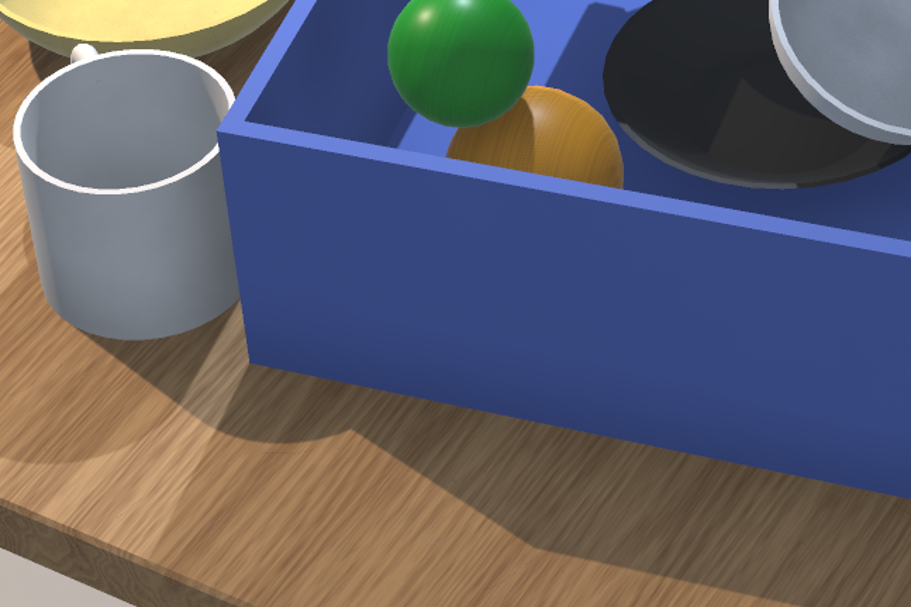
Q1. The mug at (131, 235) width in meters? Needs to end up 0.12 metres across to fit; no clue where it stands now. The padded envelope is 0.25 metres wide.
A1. I'd put it at 0.08 metres.

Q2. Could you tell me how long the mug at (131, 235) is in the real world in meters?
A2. I make the mug at (131, 235) about 0.12 metres.

